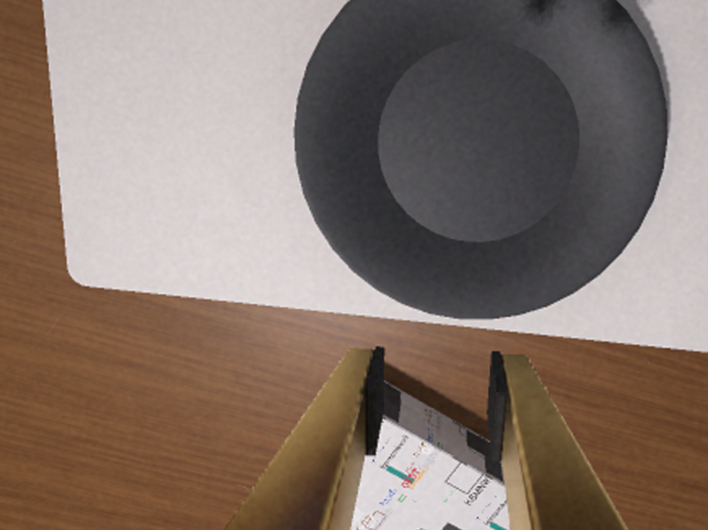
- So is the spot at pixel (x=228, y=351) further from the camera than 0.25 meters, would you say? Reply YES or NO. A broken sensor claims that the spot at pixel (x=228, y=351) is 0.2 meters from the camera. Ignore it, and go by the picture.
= YES
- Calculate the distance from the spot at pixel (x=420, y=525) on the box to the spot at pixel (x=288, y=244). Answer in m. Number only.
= 0.174
